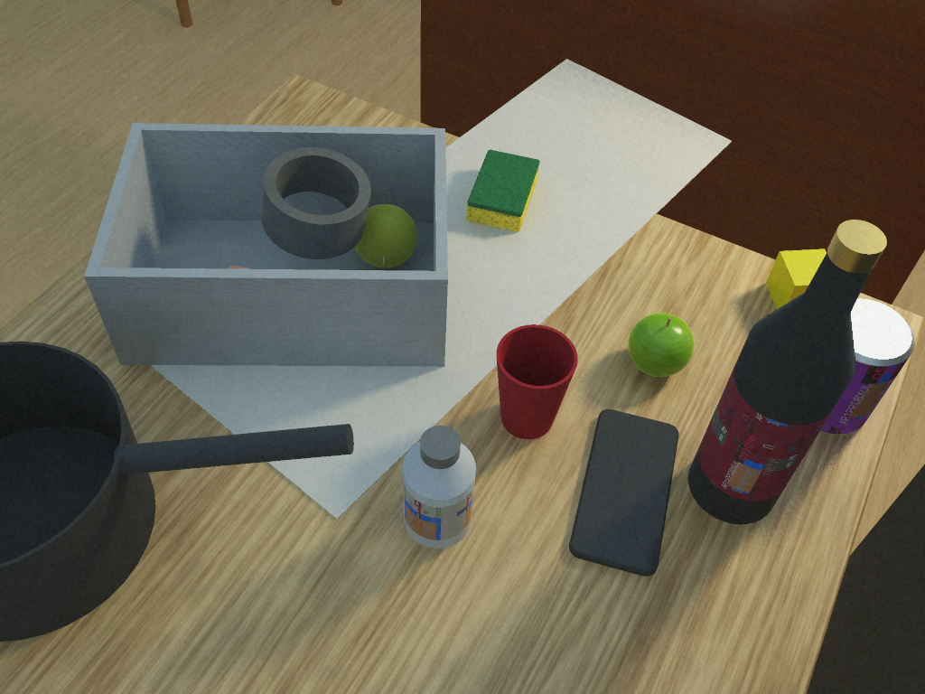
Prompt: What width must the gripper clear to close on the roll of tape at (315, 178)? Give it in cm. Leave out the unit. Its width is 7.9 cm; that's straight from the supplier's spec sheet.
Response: 7.9

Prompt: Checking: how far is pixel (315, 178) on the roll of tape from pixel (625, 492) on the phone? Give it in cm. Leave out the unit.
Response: 34.9

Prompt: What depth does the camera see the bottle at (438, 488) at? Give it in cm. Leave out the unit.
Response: 58

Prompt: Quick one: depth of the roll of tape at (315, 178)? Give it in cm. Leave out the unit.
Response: 75.3

